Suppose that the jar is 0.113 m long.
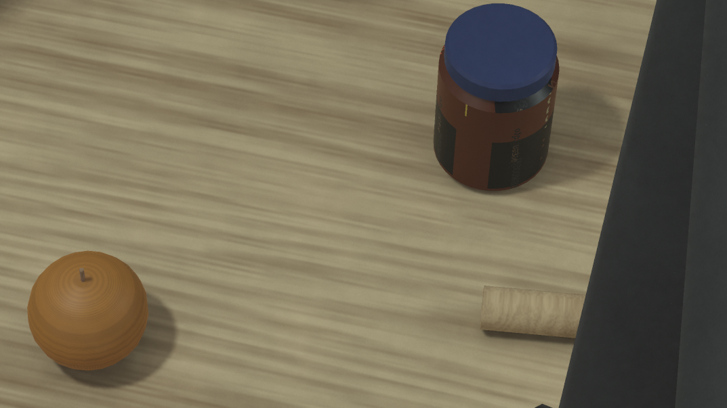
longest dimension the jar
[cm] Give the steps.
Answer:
Physical span = 11.3 cm (as stated)
No estimate is needed, so the answer is 11.3 cm.
